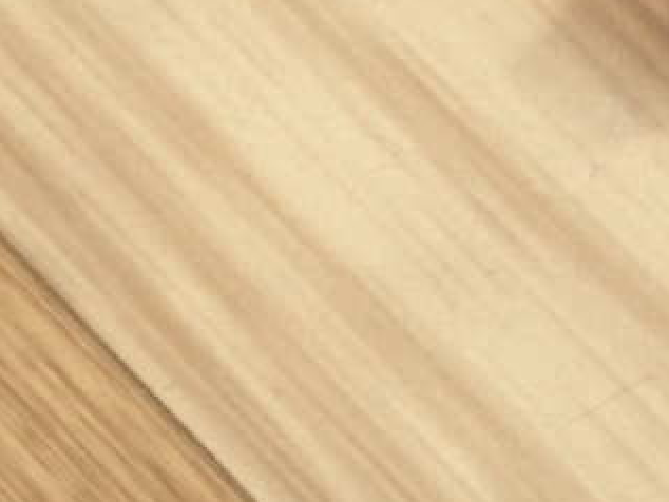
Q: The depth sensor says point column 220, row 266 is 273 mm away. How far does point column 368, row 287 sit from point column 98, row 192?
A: 72 mm
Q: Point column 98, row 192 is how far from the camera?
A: The camera is 273 mm from point column 98, row 192.
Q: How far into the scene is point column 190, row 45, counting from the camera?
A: 269 mm.
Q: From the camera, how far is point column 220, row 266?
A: No need to estimate: it's 273 mm.
